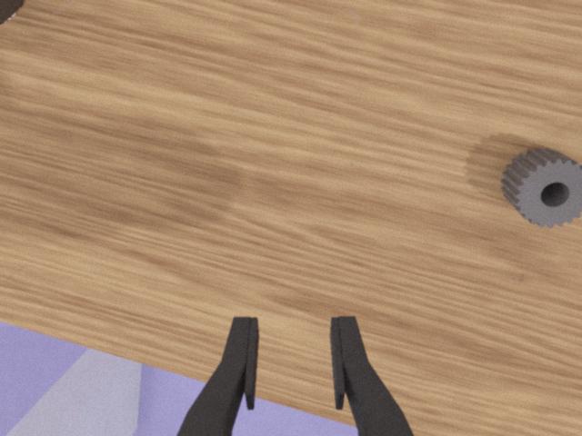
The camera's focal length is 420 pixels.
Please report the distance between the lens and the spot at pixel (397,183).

roughly 8.2 inches

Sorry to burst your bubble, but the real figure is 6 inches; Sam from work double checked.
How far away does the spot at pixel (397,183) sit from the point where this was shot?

6 inches

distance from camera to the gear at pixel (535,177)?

roughly 5 inches

